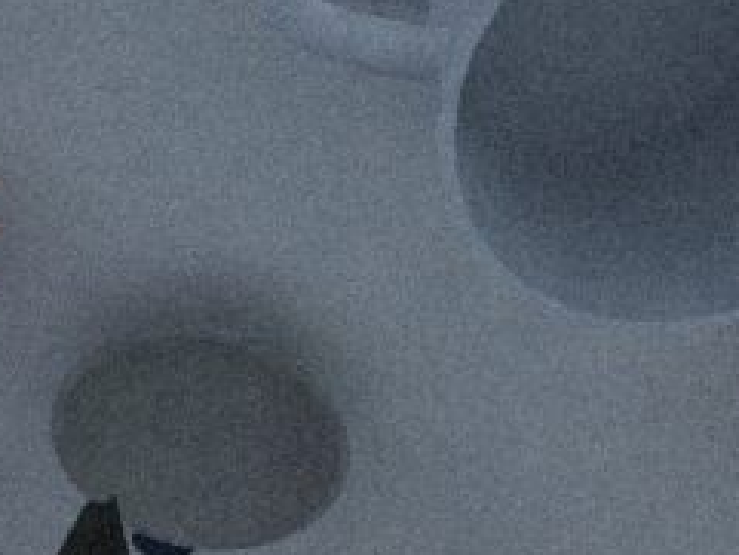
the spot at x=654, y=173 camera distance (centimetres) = 22
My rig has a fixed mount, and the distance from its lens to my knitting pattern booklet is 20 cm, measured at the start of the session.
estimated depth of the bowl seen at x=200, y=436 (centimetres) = 30
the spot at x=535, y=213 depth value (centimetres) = 20
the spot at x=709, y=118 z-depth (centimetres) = 23
